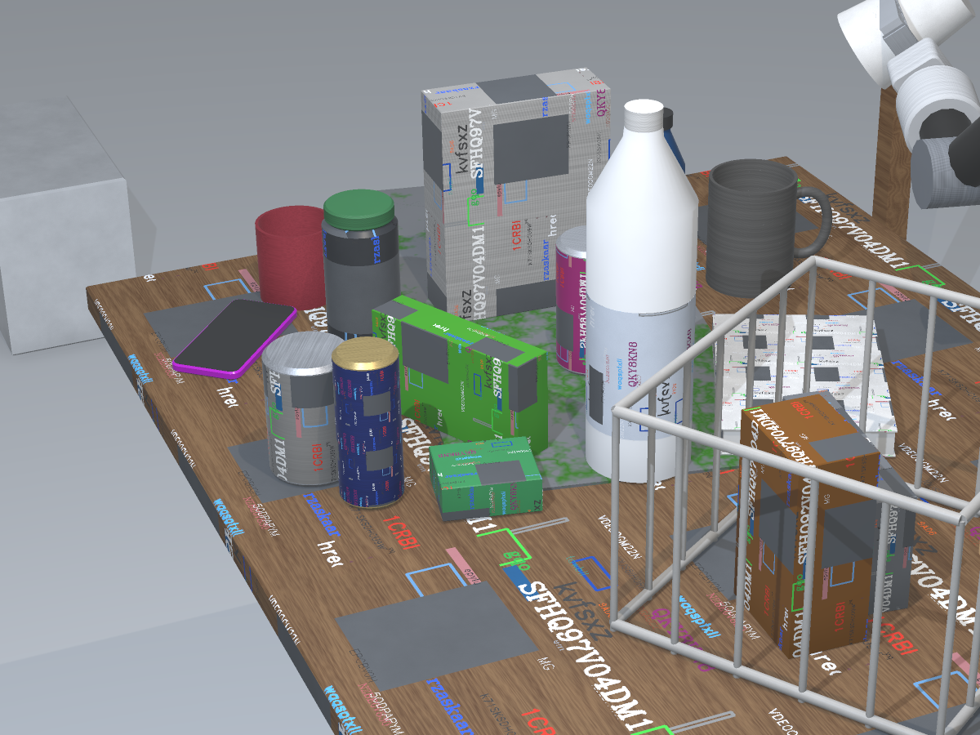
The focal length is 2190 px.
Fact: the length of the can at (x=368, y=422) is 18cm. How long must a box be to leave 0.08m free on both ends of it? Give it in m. 0.34m
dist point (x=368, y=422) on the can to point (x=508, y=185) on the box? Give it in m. ~0.47m
